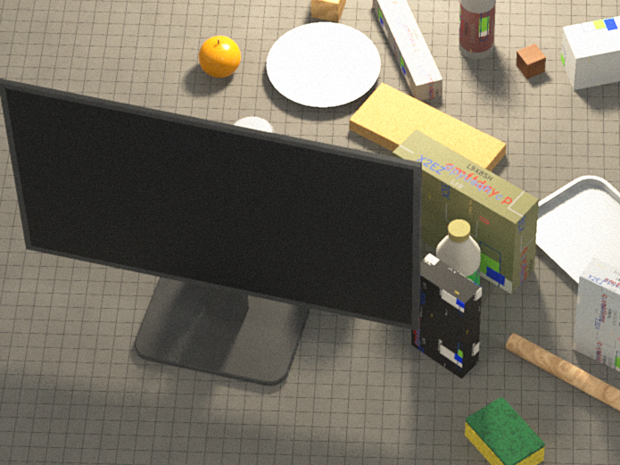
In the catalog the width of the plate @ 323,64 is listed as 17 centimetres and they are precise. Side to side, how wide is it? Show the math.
Real span = 17.0 cm (as stated)
So the width is 17.0 cm.
